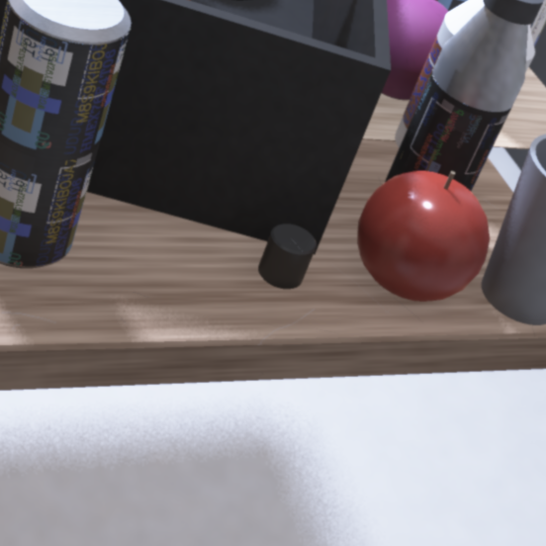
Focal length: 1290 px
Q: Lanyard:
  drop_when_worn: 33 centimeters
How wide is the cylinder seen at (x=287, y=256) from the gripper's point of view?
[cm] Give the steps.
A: Distance ≈ 66.7 cm
Endpoints: (265, 248), (307, 265)
Size in pixels = √((307 − 265)² + (265 − 248)²) = 45 px
Real size = distance × size in pixels ÷ focal length = 66.7 × 45 ÷ 1290 = 2.3 cm
